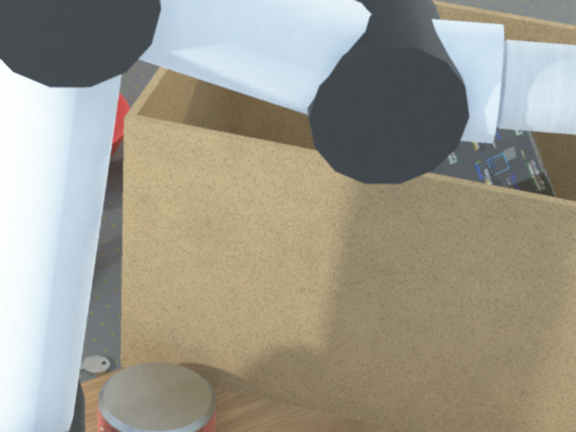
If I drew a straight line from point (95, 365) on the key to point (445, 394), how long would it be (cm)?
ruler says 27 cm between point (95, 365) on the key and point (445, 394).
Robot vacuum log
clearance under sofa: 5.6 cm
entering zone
27 cm

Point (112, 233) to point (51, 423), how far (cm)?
I get 46.1 cm.

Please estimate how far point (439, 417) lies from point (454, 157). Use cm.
19.2 cm

